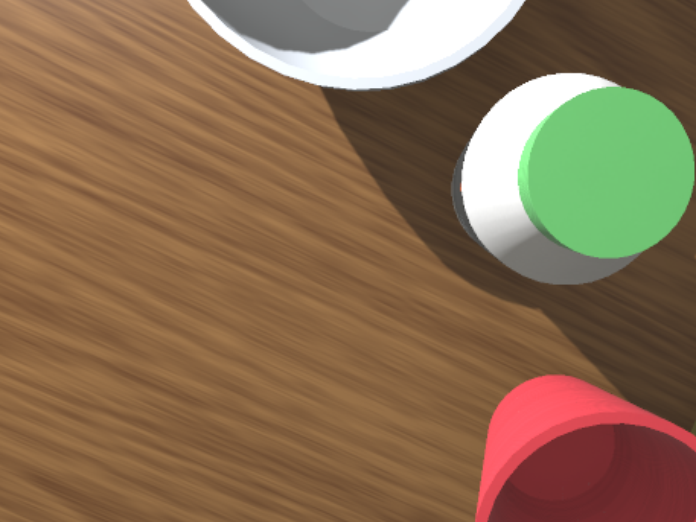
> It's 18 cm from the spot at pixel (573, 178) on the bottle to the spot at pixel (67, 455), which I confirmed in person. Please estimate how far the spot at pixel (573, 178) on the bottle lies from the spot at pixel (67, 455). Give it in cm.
18 cm
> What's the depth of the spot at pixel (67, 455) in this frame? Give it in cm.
21.4 cm
